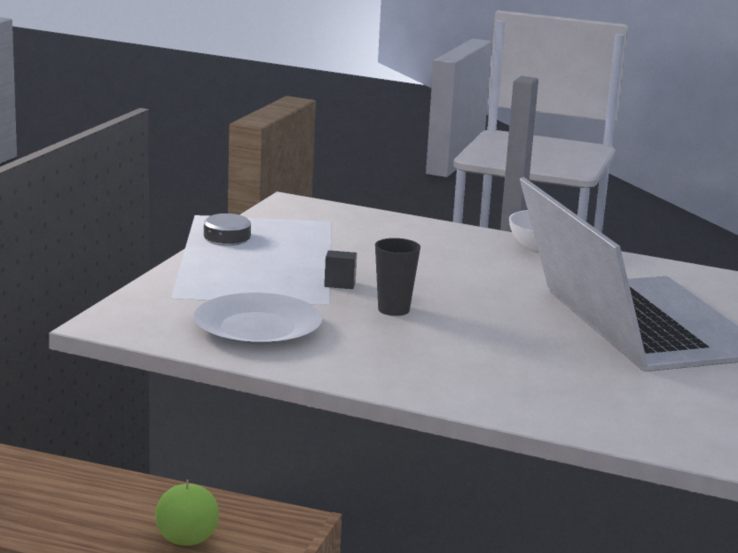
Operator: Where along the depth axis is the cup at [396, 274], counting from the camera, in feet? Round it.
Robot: roughly 8 ft
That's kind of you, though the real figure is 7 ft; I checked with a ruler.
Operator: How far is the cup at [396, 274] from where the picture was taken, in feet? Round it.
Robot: 7 ft
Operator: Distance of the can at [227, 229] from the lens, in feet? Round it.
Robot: roughly 8 ft
